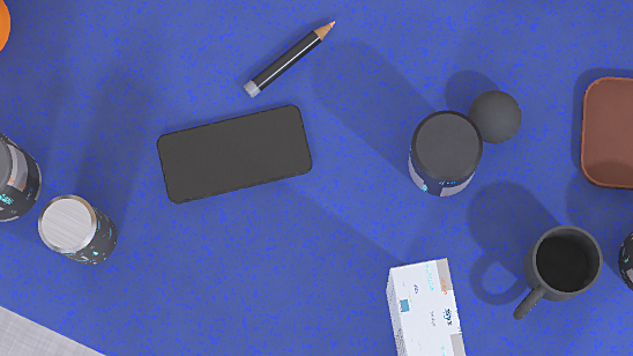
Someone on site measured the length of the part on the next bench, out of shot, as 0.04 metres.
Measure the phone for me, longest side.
0.14 metres
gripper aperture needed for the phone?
0.07 metres
